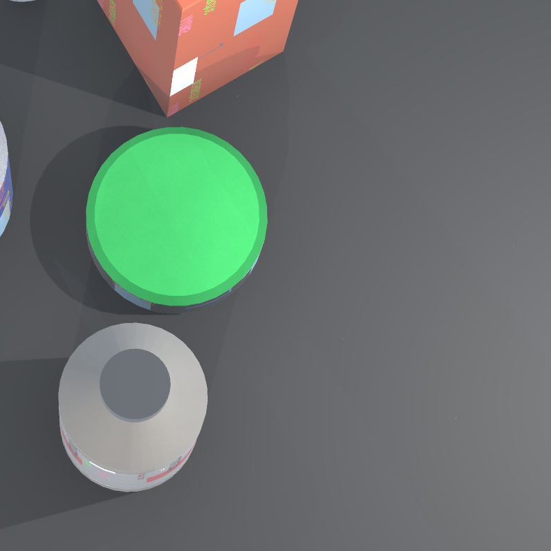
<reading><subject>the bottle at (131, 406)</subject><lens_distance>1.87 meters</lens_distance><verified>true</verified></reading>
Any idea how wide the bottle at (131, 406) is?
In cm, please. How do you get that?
Distance = 187.0 cm (as stated)
Opposite edges: (59, 407), (206, 407)
Span in pixels = 206 - 59 = 147 px
Focal length ≈ 3070 px
Actual span = distance × span in pixels / focal length = 187.0 × 147 / 3070 = 9.0 cm
